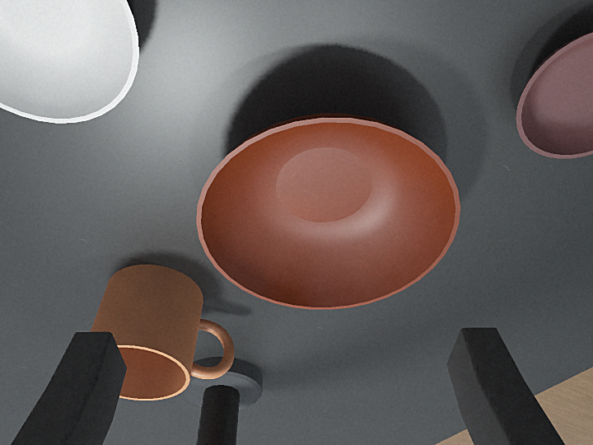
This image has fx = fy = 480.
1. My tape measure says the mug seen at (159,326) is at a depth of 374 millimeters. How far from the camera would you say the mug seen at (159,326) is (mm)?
374 millimeters
